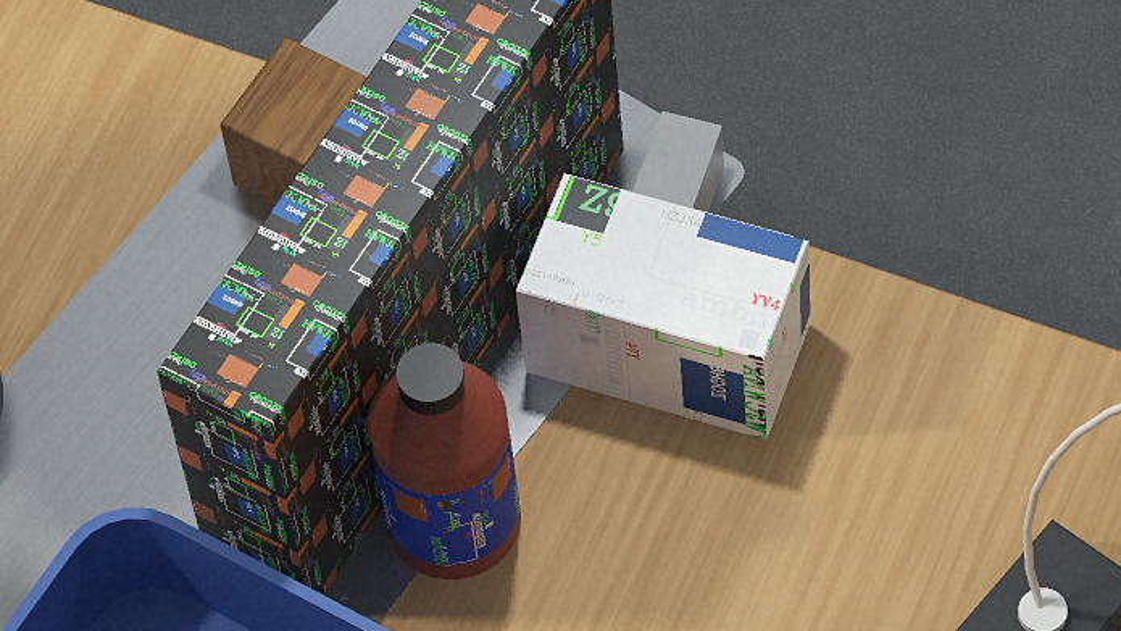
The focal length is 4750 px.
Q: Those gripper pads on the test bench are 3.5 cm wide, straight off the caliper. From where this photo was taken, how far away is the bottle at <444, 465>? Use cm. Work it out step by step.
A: Actual span: about 6.2 cm
Edge pixels: (376, 471), (512, 450)
Apparent span = sqrt((512 - 376)^2 + (471 - 450)^2) = 138 px
Distance from the camera = focal length * actual span / apparent span = 4750 * 6.2 / 138 = 213.4 cm
